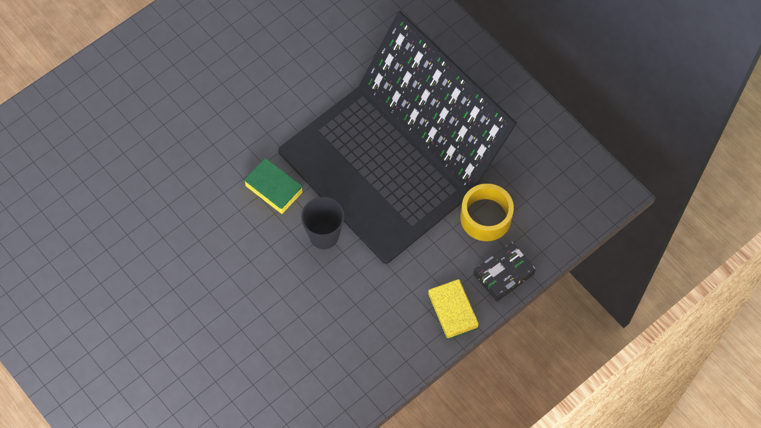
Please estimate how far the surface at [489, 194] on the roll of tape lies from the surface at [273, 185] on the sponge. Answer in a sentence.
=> Going straight from the surface at [489, 194] on the roll of tape to the surface at [273, 185] on the sponge covers 0.4 metres.
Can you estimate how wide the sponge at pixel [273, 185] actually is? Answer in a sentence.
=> The physical width of the sponge at pixel [273, 185] comes out to 0.06 metres.
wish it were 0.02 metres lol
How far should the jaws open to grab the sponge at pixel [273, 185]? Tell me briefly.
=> Edge to edge, the sponge at pixel [273, 185] spans 0.06 metres.
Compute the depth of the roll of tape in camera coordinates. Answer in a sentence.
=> Measured from the camera, the roll of tape is 2.64 metres away.
